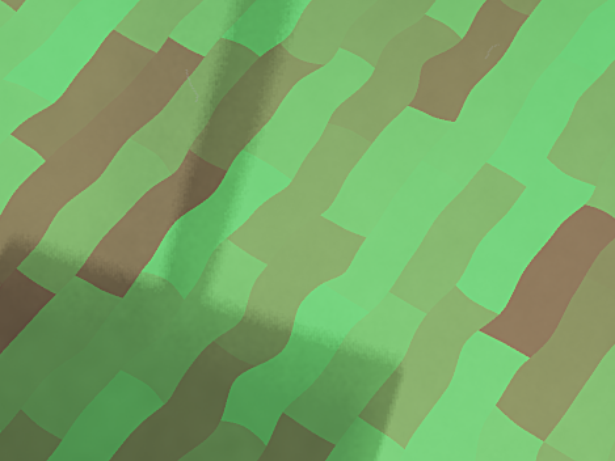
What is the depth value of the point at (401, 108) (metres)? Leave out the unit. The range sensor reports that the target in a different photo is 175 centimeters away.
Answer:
0.417
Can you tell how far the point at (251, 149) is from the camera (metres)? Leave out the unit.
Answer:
0.409
